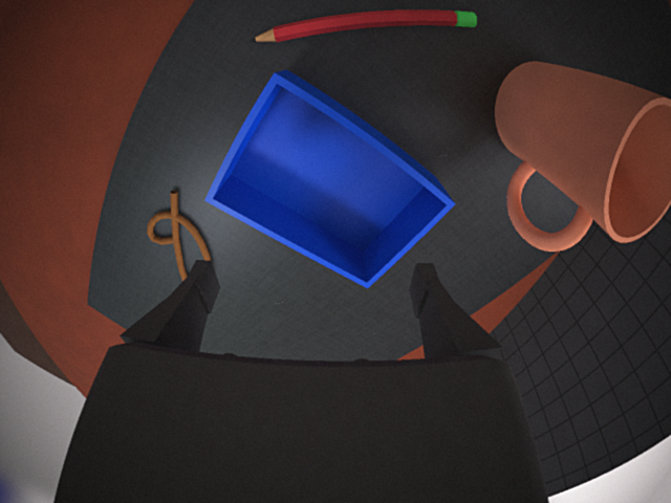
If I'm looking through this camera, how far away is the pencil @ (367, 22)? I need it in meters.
0.122 m
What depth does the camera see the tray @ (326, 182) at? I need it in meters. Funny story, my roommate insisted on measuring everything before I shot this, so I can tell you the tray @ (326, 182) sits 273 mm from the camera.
0.273 m
